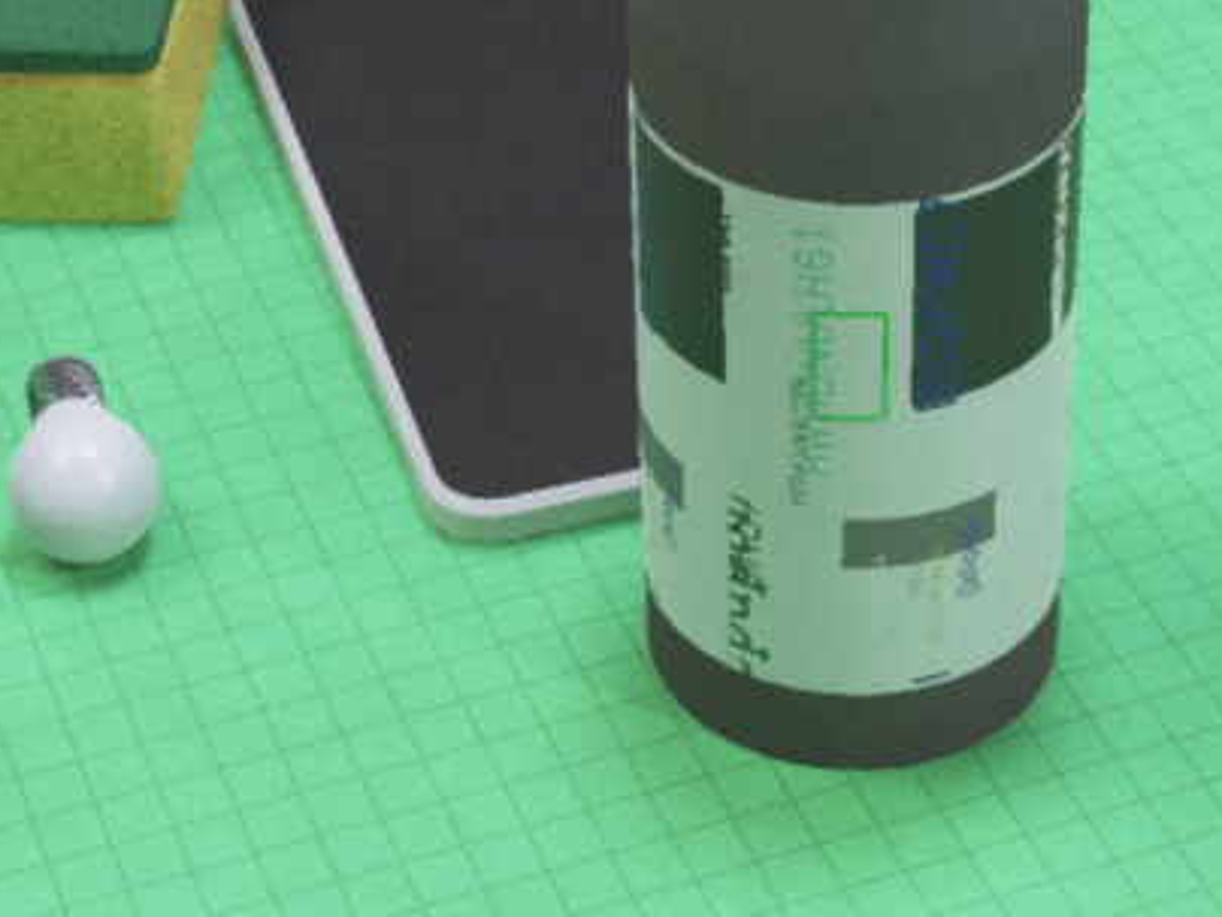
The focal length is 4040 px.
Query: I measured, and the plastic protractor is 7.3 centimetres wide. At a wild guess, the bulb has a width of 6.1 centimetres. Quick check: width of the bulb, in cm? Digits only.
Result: 2.1
